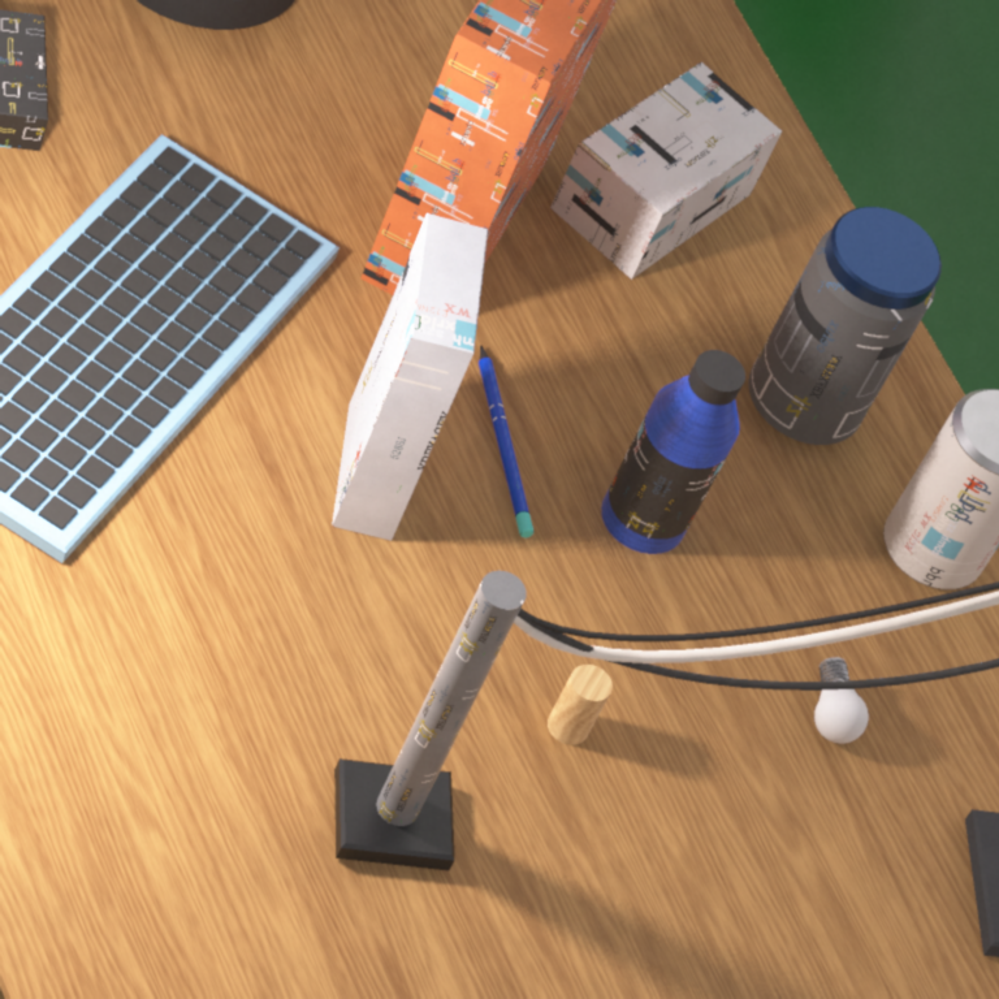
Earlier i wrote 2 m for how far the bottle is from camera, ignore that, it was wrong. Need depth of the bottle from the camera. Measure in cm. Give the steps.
Actual span ≈ 5.1 cm
Edges: (639, 430), (718, 470)
Span in the image = √((718 − 639)² + (470 − 430)²) = 89 px
Focal length ≈ 3670 px
Distance = focal length × actual span ÷ span in the image = 3670 × 5.1 ÷ 89 = 210.3 cm
